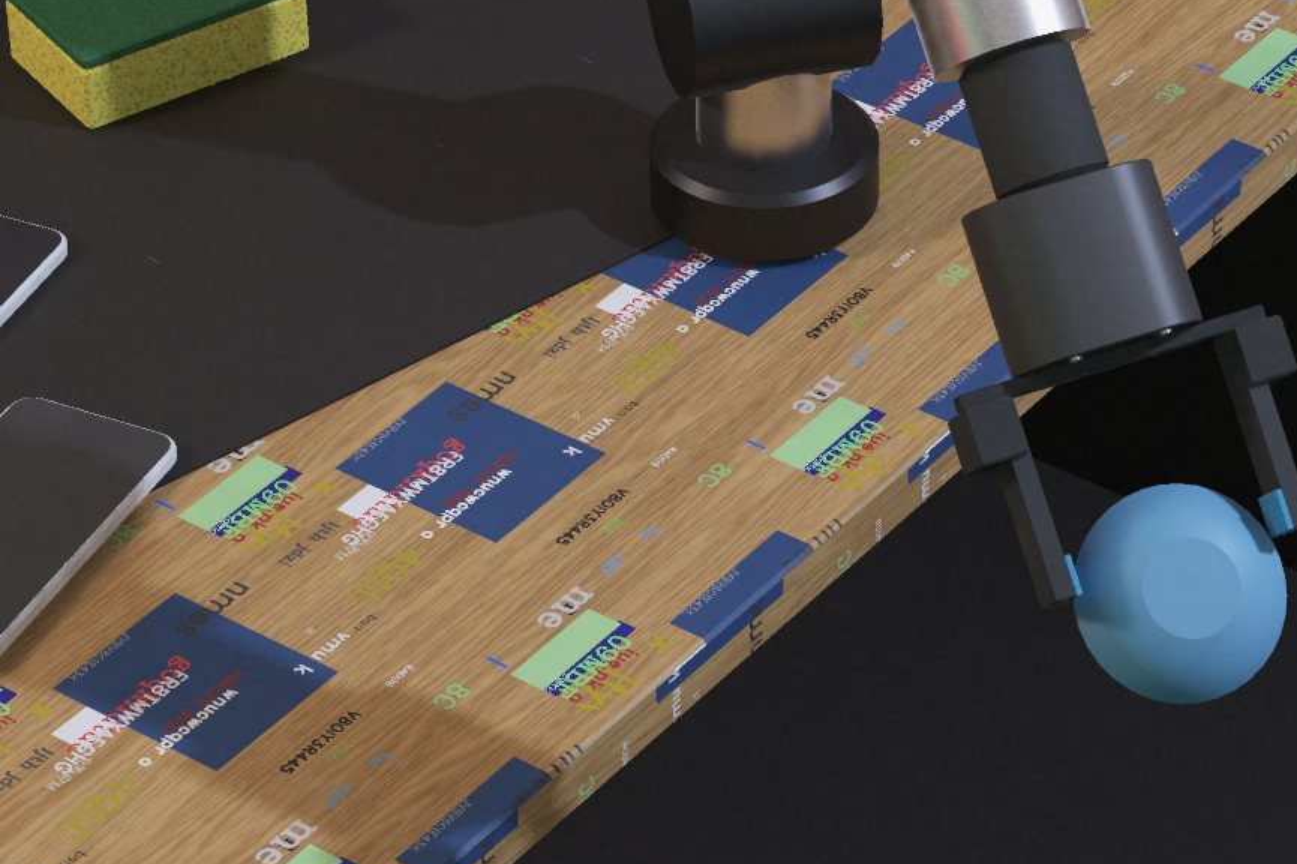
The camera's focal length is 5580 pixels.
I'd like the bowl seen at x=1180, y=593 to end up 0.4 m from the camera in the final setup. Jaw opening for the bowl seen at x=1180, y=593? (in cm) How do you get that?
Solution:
Distance ≈ 195.5 cm
Opposite edges: (1083, 593), (1285, 593)
Span in the image = 1285 - 1083 = 202 px
Real span = distance * span in the image / focal length = 195.5 * 202 / 5580 = 7.1 cm
